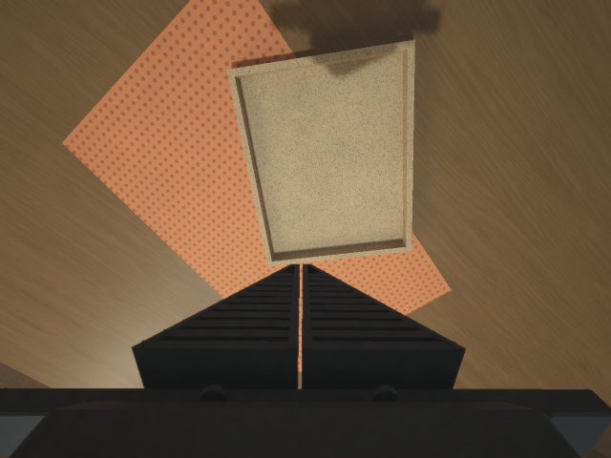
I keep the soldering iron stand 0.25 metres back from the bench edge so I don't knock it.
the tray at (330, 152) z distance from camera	0.286 metres
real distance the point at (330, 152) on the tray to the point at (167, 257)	0.245 metres
